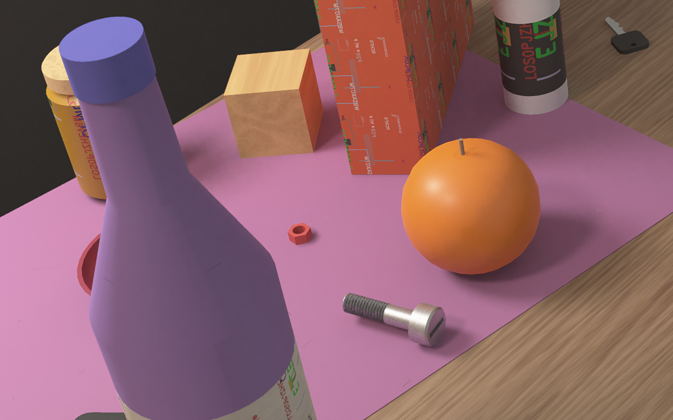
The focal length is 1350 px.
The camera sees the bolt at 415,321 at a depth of 74.4 centimeters.
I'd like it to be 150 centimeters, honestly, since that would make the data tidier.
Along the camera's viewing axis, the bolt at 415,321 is 74.4 centimeters out.
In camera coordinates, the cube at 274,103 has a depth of 91.1 centimeters.
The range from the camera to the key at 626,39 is 97.2 centimeters.
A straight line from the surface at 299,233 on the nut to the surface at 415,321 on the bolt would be 13.2 centimeters long.
